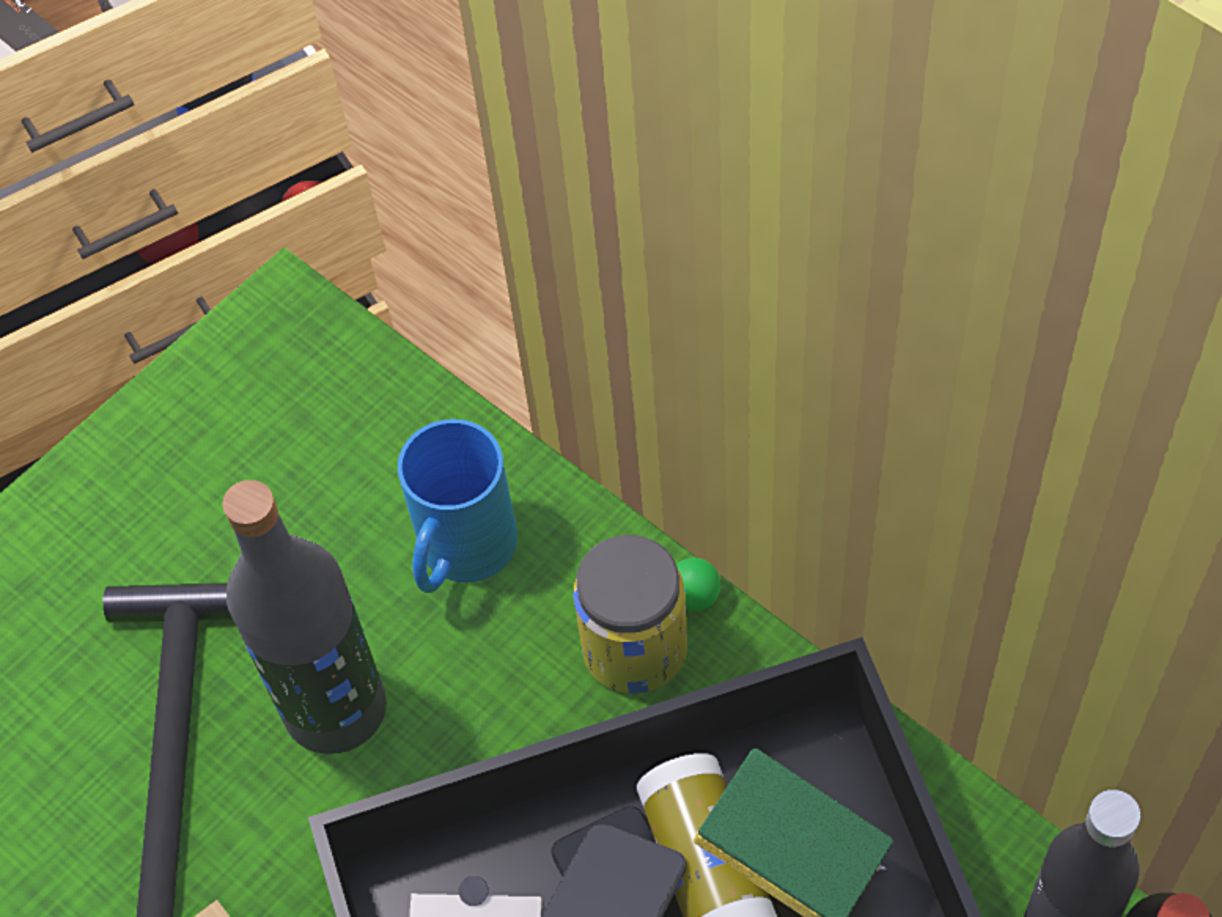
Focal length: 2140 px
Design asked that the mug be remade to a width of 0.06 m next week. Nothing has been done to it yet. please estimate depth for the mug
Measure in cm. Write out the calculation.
True span ~ 7.1 cm
Opposite edges: (408, 510), (508, 495)
Span in pixels = sqrt((508 - 408)**2 + (510 - 495)**2) = 101 px
Depth = focal length * true span / span in pixels = 2140 * 7.1 / 101 = 150.4 cm
